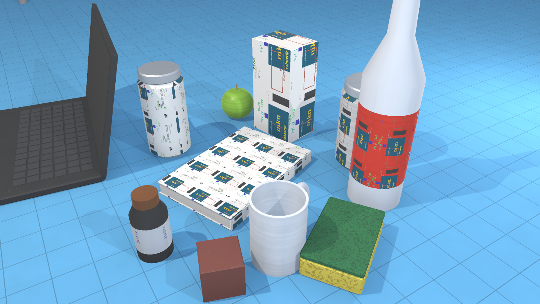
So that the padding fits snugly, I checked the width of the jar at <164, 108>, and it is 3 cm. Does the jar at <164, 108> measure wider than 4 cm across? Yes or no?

No

